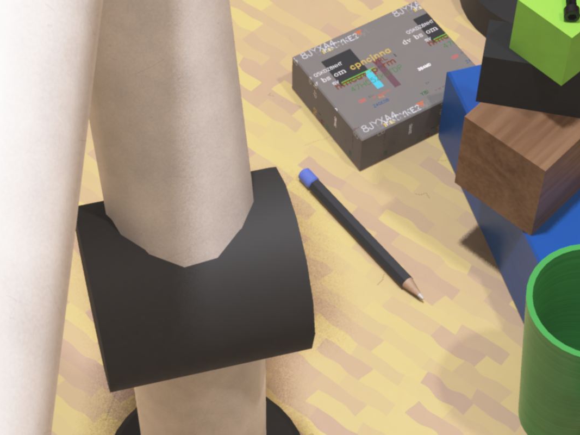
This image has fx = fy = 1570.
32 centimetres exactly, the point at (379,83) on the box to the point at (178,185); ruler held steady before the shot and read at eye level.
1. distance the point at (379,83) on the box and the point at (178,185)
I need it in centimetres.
32 centimetres
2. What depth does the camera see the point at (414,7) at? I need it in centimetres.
about 84.9 centimetres
